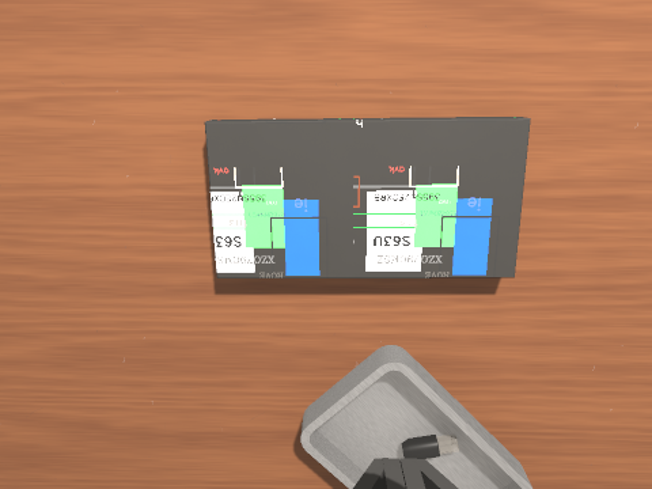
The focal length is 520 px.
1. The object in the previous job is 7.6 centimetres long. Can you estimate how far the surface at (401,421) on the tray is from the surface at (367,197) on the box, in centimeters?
18.6 centimetres
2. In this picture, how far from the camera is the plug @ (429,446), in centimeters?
39.4 centimetres
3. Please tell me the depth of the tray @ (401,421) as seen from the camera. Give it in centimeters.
40.4 centimetres
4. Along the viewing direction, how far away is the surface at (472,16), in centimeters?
32 centimetres
